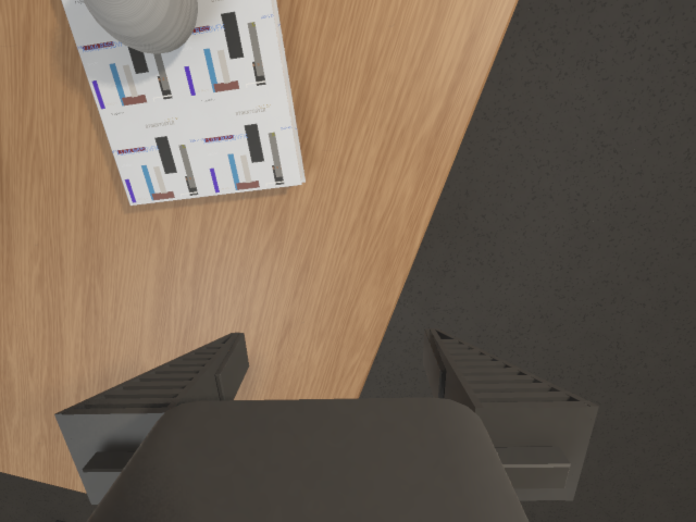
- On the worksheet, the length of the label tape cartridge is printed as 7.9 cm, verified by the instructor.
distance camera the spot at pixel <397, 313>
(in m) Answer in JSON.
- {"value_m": 1.036}
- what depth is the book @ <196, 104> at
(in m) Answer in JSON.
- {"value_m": 0.223}
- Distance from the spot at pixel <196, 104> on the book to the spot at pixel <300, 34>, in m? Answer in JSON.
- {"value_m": 0.084}
